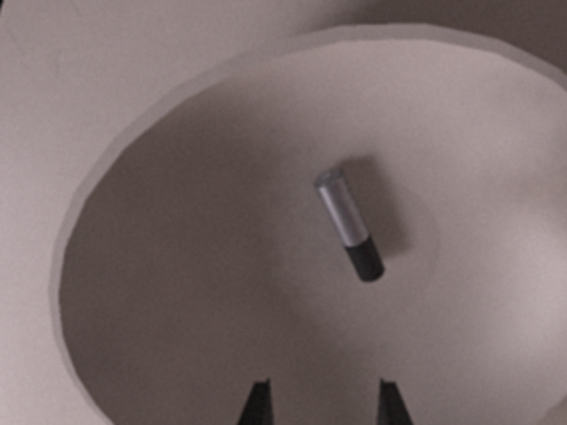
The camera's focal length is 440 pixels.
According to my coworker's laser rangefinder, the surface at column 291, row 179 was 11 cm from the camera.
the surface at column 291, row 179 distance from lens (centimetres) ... 11
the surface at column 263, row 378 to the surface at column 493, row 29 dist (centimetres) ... 12
